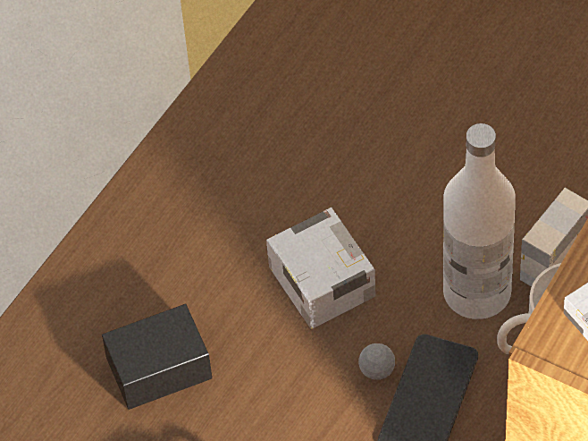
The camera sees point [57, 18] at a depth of 415 centimeters.
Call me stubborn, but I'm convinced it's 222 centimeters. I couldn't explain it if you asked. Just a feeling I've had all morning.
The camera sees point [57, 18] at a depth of 415 centimeters.
